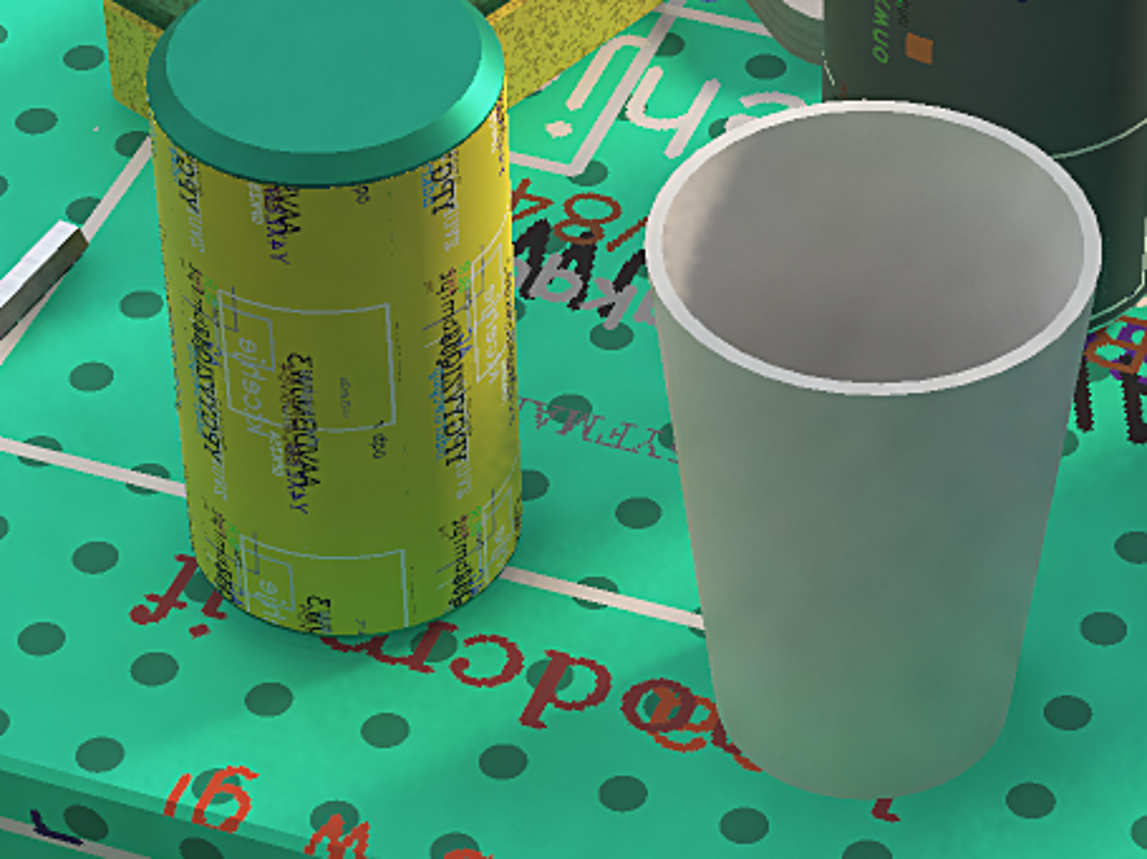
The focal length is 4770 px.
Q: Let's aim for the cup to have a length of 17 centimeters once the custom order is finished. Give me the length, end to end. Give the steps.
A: Distance ≈ 88.5 cm
Edge pixels: (850, 101), (955, 773)
Span in pixels = √((955 − 850)² + (773 − 101)²) = 680 px
True span = distance × span in pixels ÷ focal length = 88.5 × 680 ÷ 4770 = 12.6 cm
